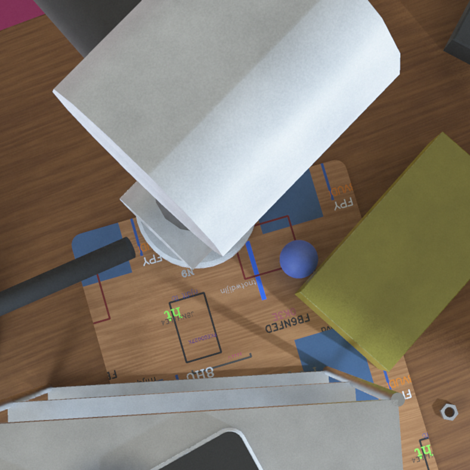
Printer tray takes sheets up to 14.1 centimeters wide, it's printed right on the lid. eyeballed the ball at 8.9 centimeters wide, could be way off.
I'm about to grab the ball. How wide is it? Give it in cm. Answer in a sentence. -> I'd put it at 3.8 centimeters.
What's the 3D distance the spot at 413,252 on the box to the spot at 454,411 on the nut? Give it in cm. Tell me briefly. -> 18.3 centimeters
